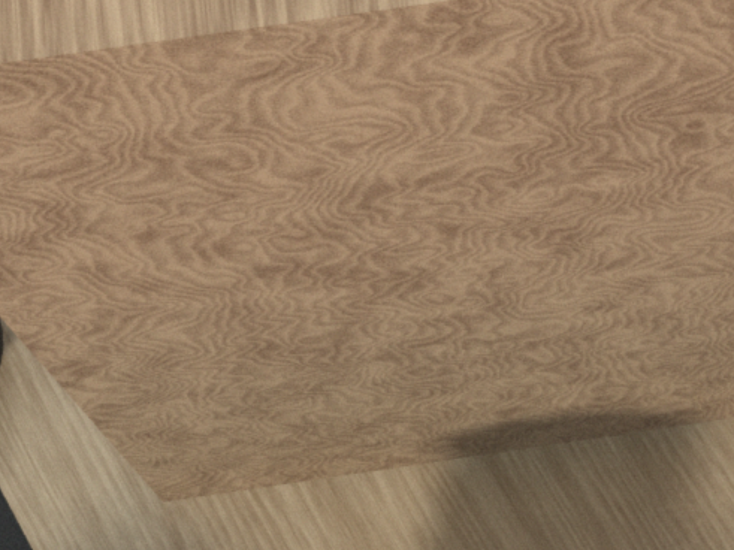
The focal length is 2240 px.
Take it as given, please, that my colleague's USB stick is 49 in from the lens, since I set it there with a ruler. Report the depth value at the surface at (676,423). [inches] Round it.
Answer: 28
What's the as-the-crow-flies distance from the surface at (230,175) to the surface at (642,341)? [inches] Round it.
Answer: 8
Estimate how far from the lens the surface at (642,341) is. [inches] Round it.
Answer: 24
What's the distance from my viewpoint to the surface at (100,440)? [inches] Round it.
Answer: 29
